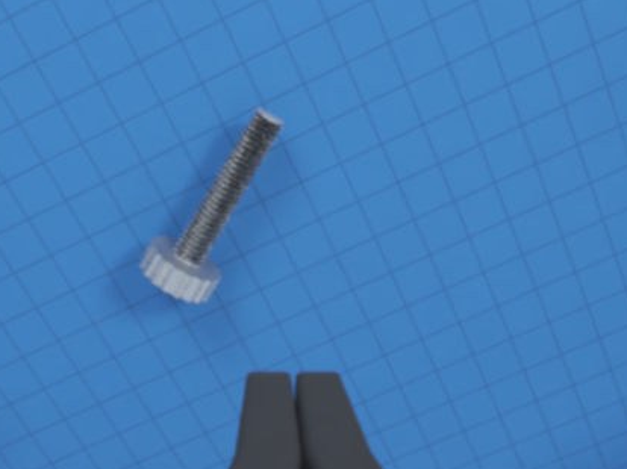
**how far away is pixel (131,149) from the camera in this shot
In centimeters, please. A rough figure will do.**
25 centimetres

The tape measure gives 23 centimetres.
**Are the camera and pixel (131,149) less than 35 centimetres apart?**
Yes

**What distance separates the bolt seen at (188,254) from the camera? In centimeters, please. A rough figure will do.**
23 centimetres

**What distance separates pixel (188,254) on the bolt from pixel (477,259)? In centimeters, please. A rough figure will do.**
11 centimetres

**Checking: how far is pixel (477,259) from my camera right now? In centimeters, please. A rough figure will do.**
26 centimetres

